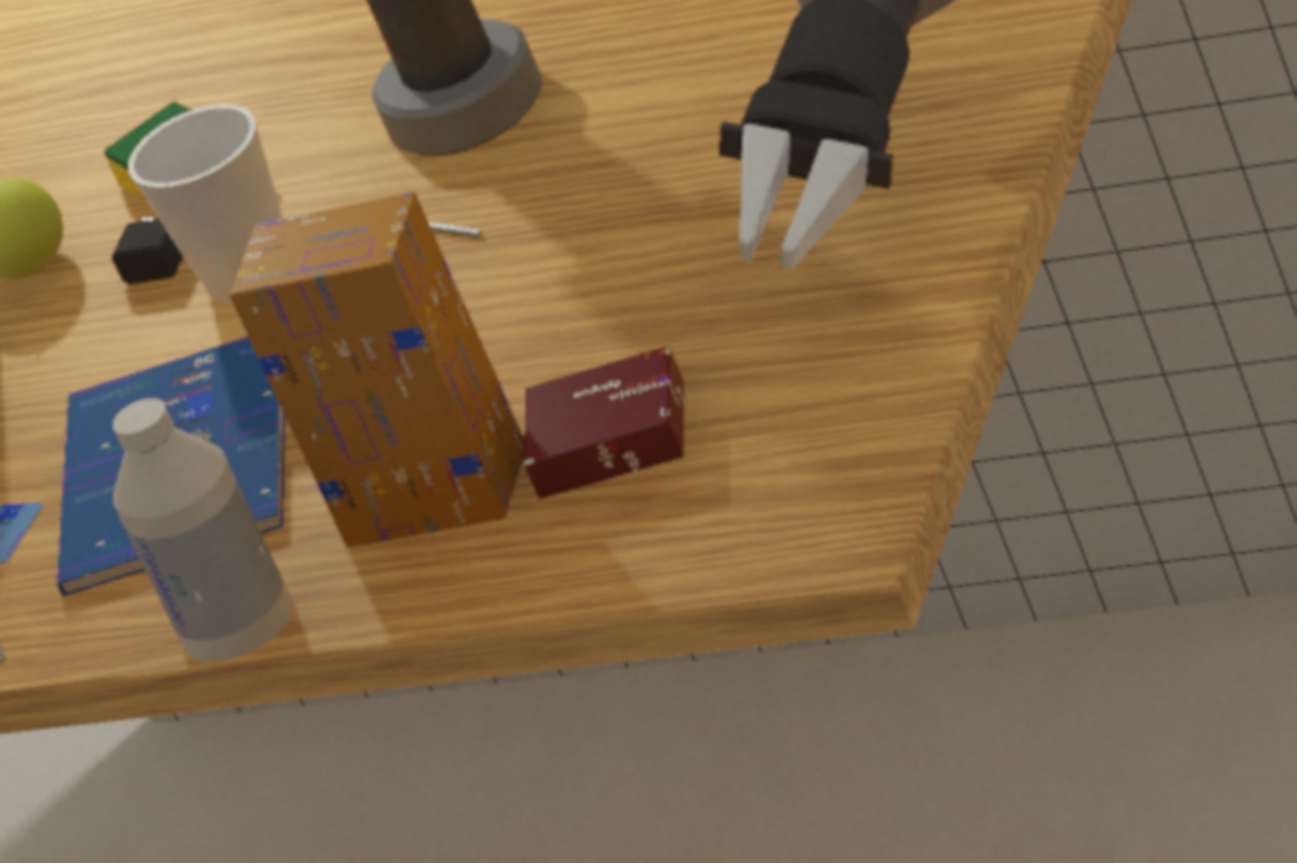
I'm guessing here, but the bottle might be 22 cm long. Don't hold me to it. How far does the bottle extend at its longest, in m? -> The overall length of the bottle works out to 0.15 m.
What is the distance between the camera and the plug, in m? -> Along the camera's viewing axis, the plug is 4.23 m out.
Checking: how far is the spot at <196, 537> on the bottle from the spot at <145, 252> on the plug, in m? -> Measured in 3D, the distance from the spot at <196, 537> on the bottle to the spot at <145, 252> on the plug is 0.42 m.
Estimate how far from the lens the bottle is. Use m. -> The camera sees the bottle at a depth of 3.84 m.
